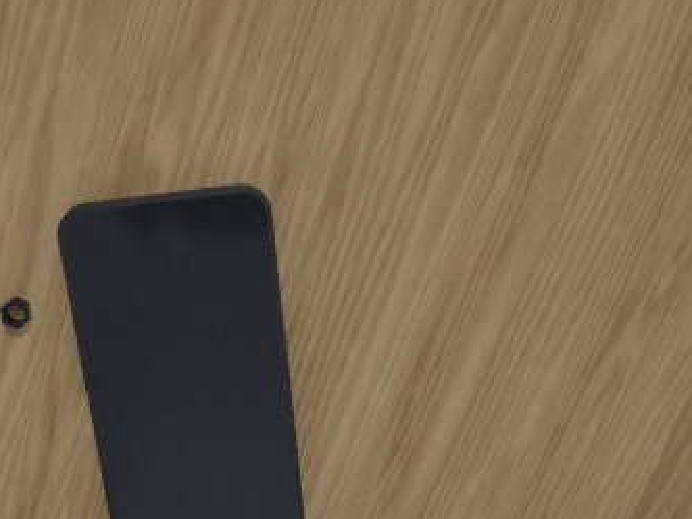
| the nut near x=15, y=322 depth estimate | 0.31 m |
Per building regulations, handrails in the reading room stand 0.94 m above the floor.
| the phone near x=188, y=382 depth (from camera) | 0.32 m |
